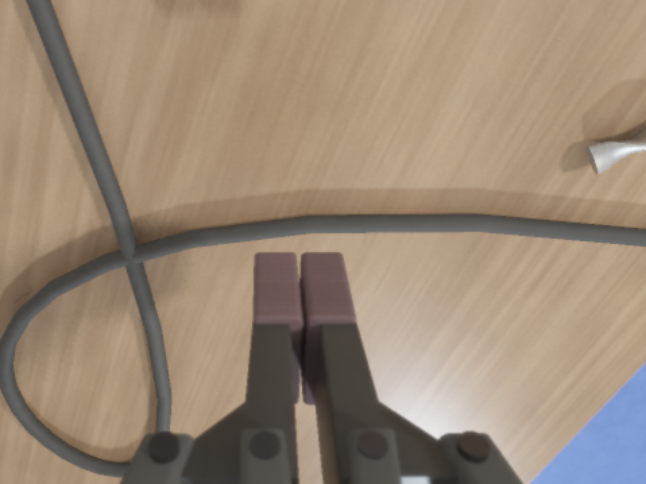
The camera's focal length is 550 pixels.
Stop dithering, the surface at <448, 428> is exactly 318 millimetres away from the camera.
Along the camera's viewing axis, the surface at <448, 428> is 318 millimetres out.
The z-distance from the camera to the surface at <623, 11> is 201 millimetres.
